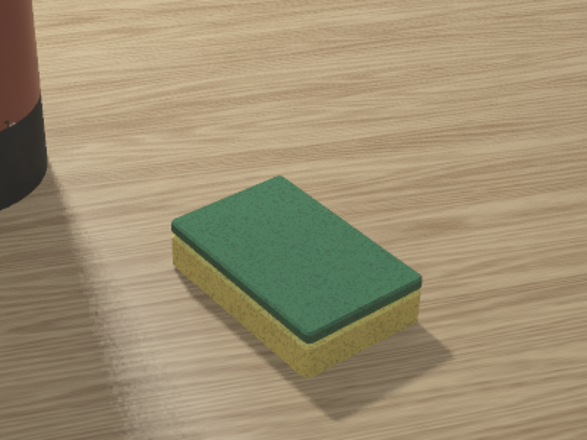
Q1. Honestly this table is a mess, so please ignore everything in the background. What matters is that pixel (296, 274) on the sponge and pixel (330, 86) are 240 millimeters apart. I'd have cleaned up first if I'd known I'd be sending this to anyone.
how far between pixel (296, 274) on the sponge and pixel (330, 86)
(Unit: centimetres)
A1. 24 cm

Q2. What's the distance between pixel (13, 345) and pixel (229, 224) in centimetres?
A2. 12.3 cm

